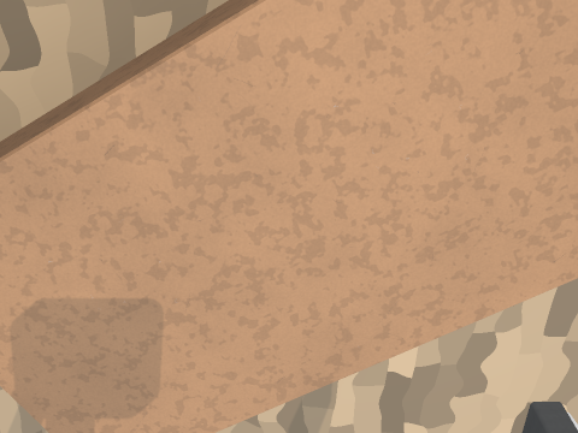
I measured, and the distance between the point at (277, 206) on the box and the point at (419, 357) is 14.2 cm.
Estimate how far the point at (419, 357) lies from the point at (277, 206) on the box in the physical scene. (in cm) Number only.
14.2
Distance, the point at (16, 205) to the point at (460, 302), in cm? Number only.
16.7
